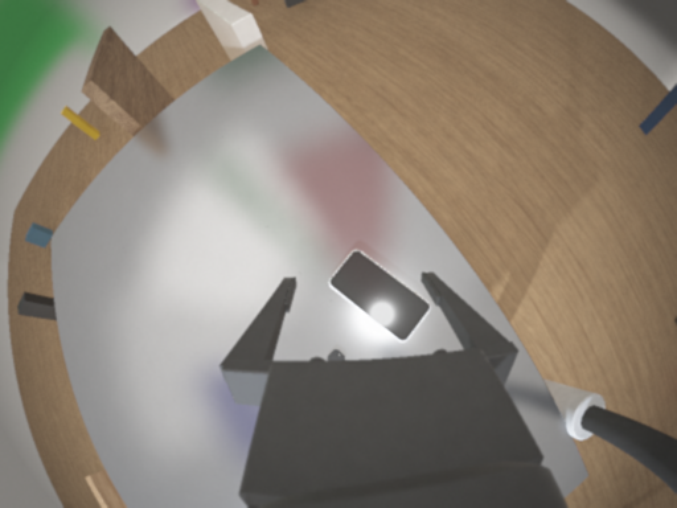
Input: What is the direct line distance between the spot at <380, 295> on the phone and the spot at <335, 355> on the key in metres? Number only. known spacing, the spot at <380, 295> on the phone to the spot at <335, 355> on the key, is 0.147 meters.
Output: 0.147
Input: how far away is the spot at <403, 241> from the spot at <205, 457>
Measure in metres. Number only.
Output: 0.705
